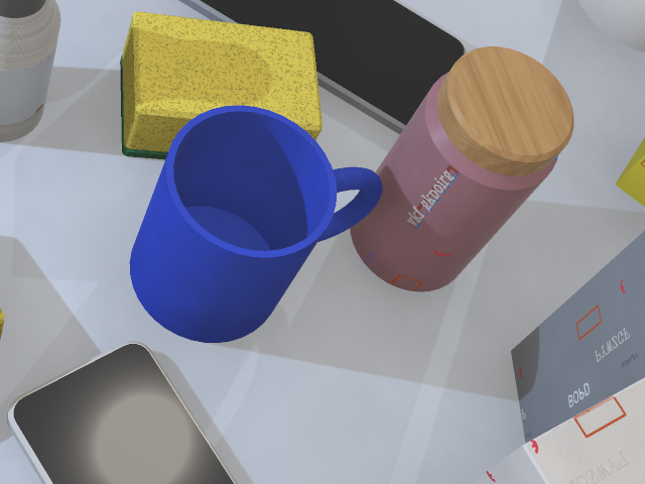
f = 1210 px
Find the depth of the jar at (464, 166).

496 millimetres.

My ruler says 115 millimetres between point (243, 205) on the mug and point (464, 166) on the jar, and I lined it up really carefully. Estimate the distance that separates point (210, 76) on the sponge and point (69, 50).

It comes to 78 millimetres.

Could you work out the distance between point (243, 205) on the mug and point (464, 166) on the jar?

You said it's 115 millimetres.

